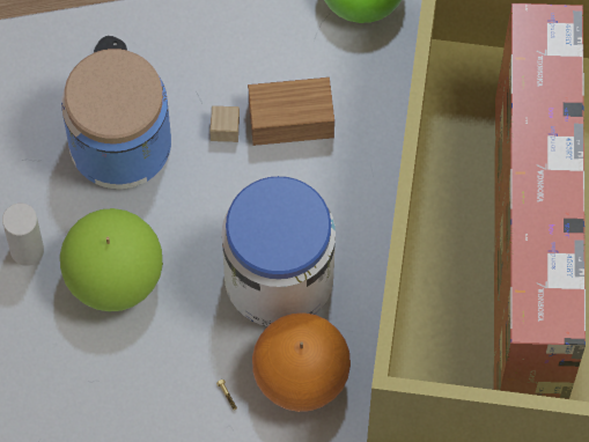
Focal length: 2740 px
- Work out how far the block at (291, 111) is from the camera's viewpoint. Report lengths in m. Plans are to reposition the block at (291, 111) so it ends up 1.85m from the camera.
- 2.26m
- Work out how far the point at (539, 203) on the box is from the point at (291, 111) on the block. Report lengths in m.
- 0.28m
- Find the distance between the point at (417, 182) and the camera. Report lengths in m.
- 2.27m
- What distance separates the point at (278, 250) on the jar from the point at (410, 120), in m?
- 0.14m
